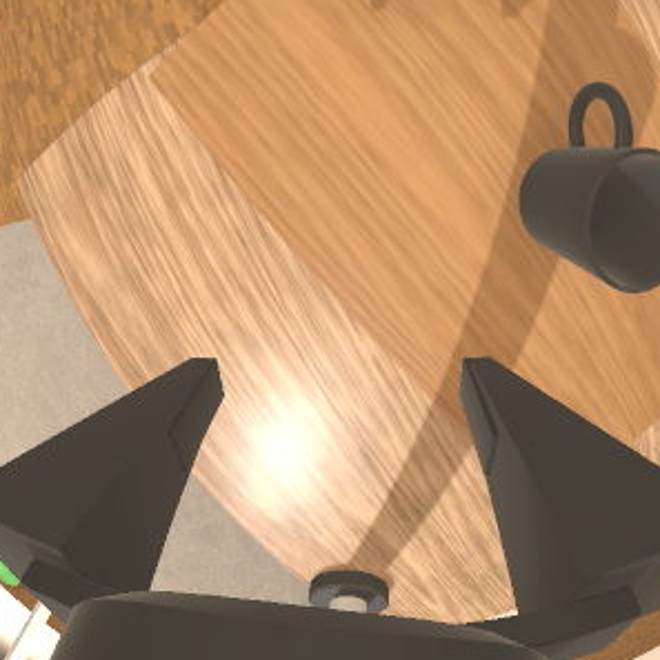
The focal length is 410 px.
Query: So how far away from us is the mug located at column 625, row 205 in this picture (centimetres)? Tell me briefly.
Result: Approximately 20.3 centimeters.
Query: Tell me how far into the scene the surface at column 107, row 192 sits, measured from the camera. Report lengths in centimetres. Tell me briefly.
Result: Looks like 26.2 centimeters.
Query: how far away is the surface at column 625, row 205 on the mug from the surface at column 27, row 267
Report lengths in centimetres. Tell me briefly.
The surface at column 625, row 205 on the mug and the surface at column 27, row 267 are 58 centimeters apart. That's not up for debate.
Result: It comes to 58 centimeters.
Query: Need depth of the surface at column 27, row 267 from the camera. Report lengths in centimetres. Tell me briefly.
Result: The depth is 39.5 centimeters.
